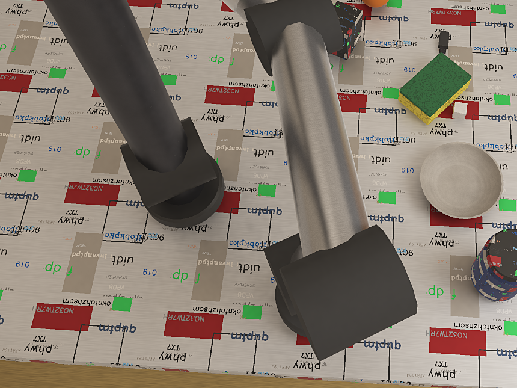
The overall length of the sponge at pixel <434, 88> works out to 0.119m.
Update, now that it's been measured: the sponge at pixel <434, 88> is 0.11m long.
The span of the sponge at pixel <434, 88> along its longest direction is 0.11m.
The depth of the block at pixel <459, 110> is 1.091m.
